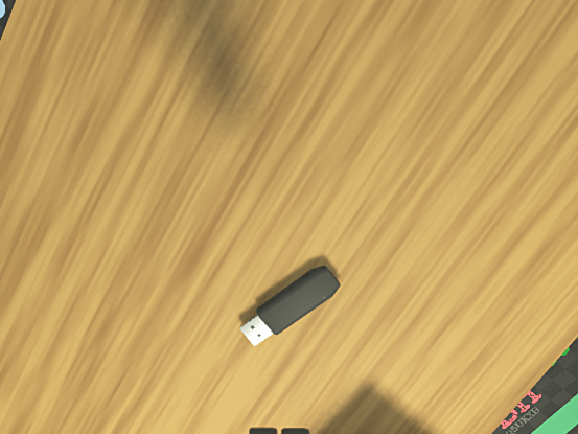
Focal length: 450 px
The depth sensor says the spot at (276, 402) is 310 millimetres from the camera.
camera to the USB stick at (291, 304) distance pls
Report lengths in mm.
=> 283
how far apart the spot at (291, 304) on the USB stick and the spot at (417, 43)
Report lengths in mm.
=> 170
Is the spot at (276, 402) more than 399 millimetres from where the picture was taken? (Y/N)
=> N
